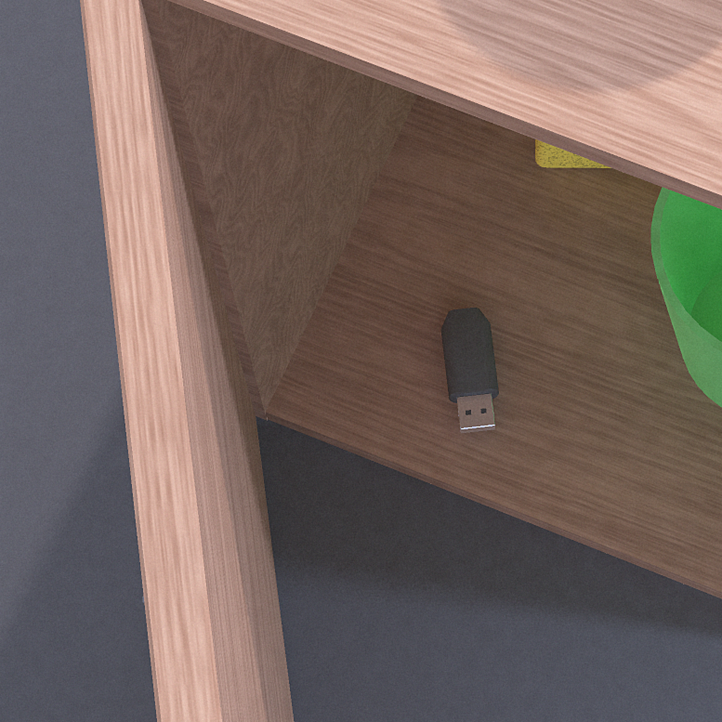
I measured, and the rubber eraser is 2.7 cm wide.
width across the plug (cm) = 1.7
